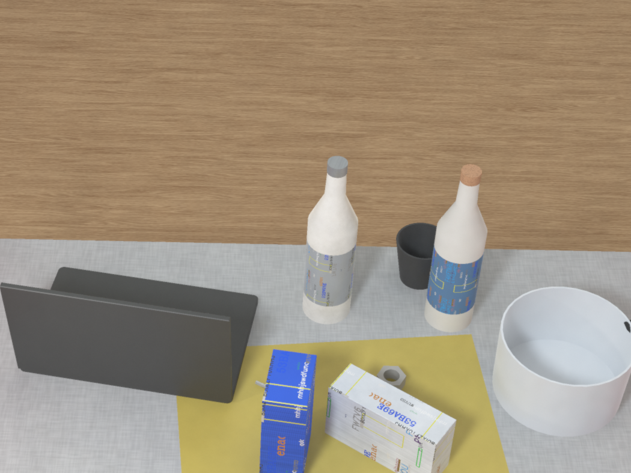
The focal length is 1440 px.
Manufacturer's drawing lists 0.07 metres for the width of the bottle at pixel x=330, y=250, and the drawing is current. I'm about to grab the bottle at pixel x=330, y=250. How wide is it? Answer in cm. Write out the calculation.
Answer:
Real span ≈ 7.0 cm (your figure)
So the width is 7.0 cm.
